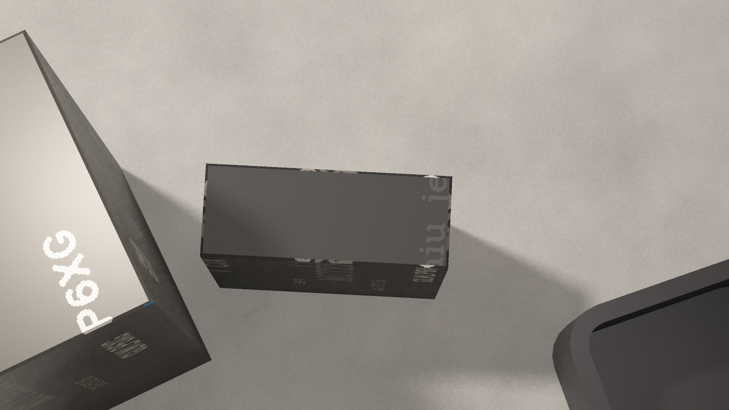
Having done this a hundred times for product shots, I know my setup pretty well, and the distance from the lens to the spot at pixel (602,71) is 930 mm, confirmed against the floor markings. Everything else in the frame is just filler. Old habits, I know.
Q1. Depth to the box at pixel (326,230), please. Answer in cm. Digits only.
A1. 79

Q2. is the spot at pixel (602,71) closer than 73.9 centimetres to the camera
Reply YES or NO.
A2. NO

